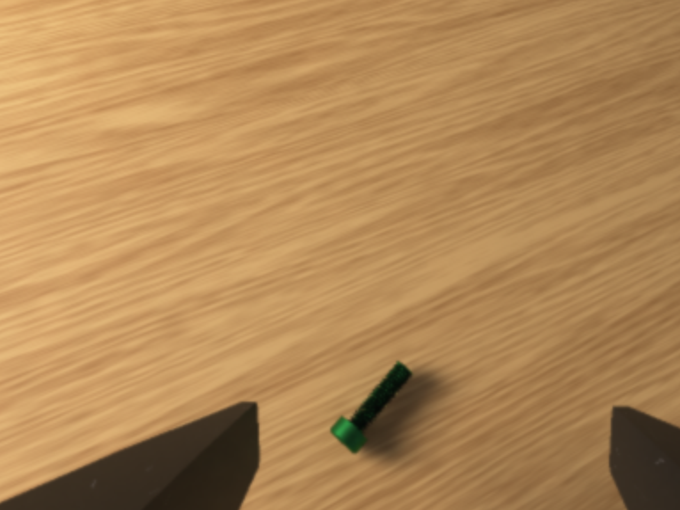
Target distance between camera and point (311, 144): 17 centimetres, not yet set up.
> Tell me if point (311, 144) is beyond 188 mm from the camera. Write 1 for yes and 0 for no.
1
